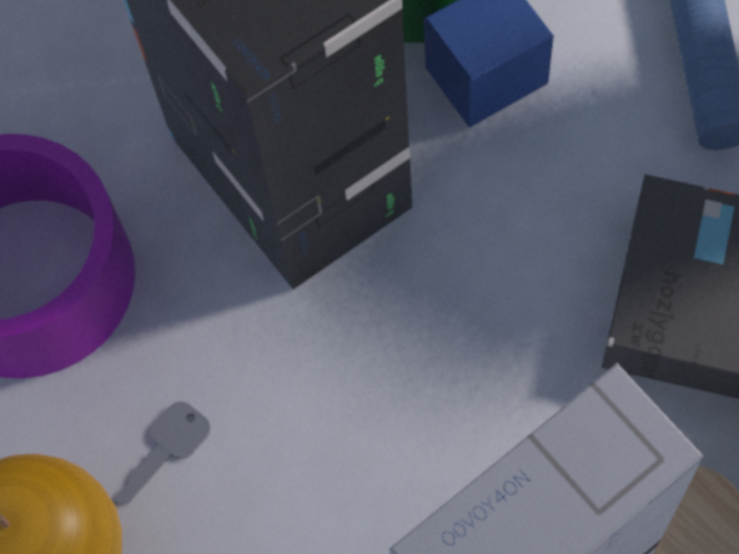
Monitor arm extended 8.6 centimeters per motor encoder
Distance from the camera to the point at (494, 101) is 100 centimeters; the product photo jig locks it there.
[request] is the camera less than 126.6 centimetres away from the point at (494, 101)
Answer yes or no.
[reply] Yes
